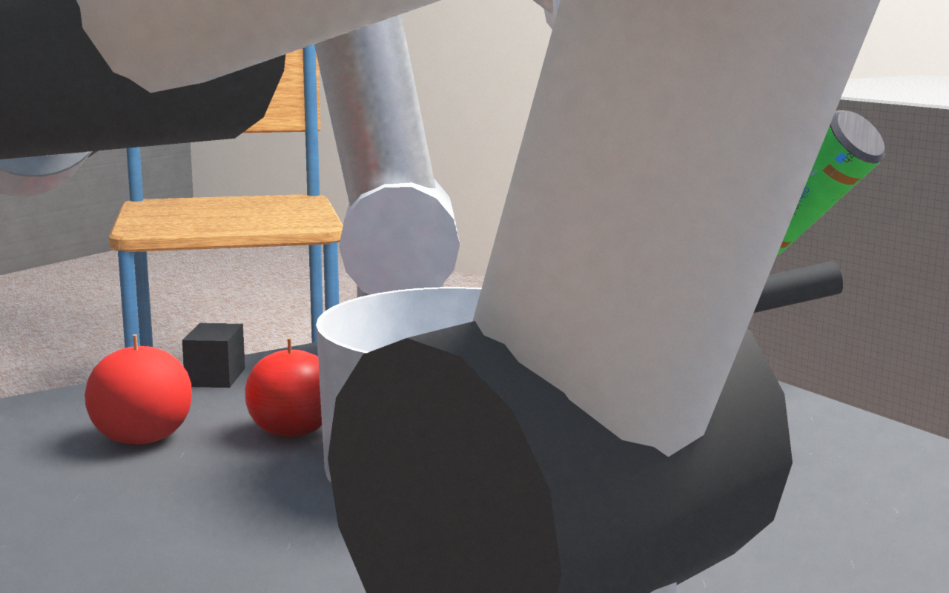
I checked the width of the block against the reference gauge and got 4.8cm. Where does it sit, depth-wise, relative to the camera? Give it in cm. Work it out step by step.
Real size ≈ 4.8 cm (your figure)
Edge pixels: (183, 355), (244, 355)
Apparent size = 244 - 183 = 61 px
Focal length ≈ 1160 px
Depth = focal length * real size / apparent size = 1160 * 4.8 / 61 = 91.3 cm
